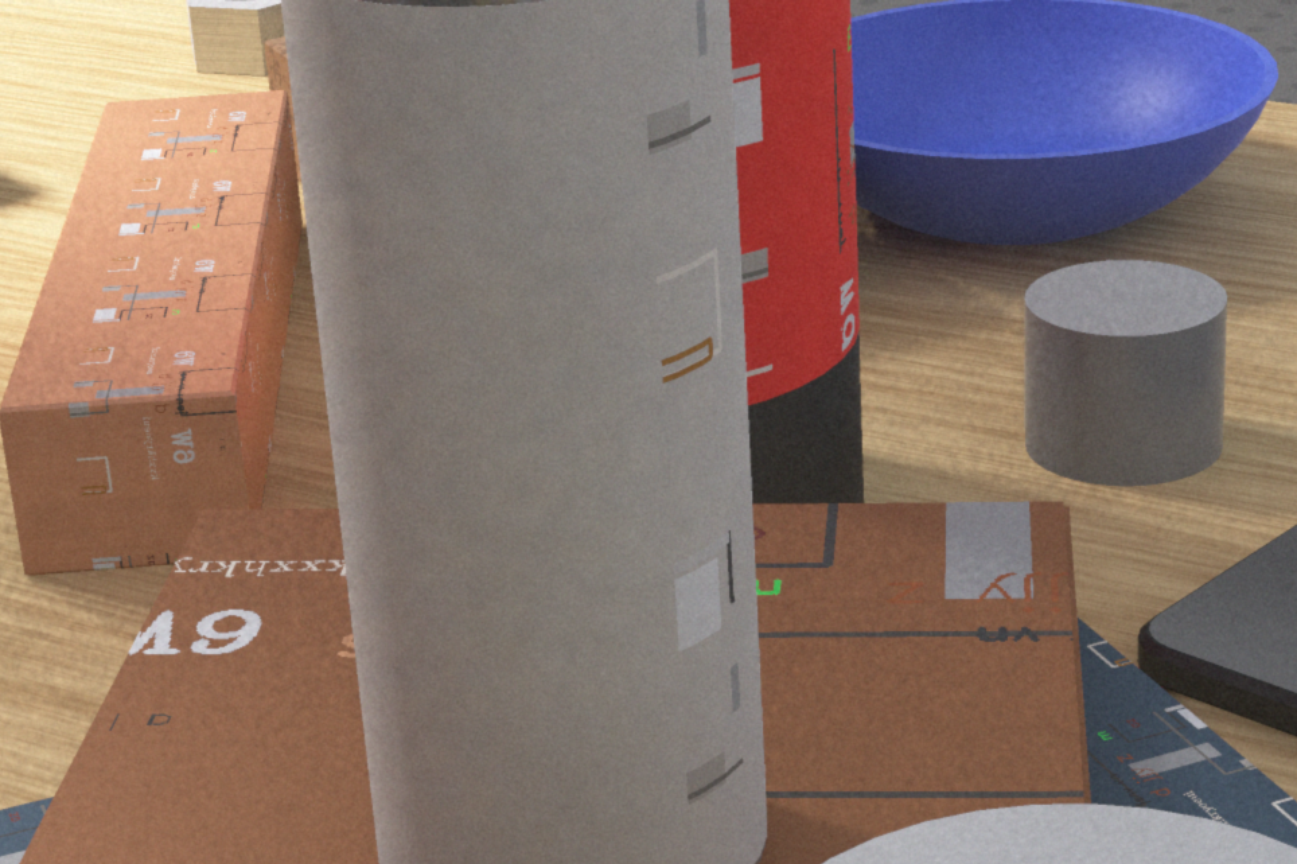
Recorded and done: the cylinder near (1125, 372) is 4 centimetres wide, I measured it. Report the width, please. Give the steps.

Real size = 4.0 cm (from the question)
No estimate is needed, so the answer is 4.0 cm.
